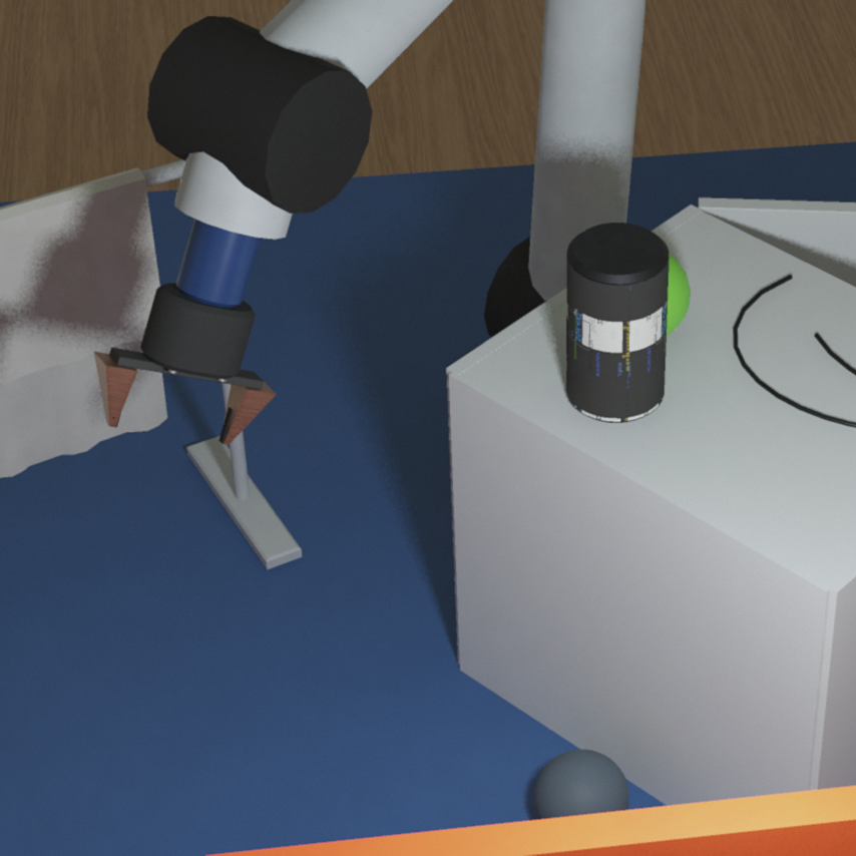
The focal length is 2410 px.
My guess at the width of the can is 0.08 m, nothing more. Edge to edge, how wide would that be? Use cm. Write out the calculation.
Depth ≈ 156.0 cm
Edges: (566, 322), (666, 322)
Apparent size = 666 - 566 = 100 px
Physical size = depth × apparent size / focal length = 156.0 × 100 / 2410 = 6.5 cm
